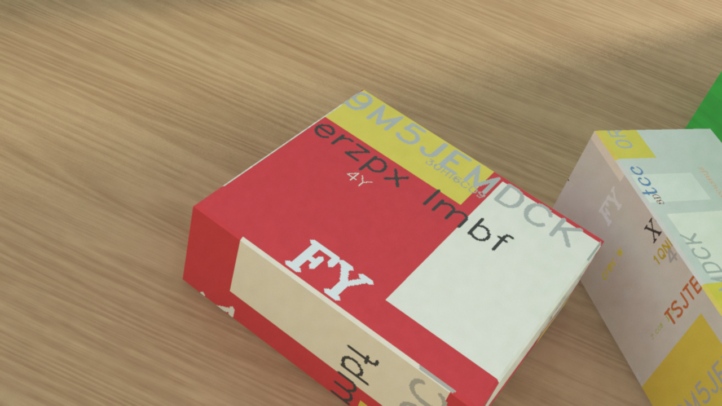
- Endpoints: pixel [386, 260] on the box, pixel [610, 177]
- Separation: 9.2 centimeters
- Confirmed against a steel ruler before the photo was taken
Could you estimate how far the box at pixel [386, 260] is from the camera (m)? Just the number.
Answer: 0.252
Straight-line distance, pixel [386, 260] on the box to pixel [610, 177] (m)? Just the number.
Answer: 0.092
